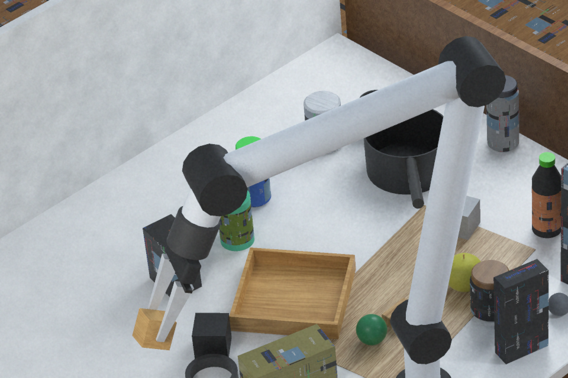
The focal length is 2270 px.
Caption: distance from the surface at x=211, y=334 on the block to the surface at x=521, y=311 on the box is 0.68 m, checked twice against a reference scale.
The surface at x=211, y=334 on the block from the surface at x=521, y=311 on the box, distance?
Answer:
0.68 m.
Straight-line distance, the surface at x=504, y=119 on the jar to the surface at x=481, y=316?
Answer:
0.61 m.
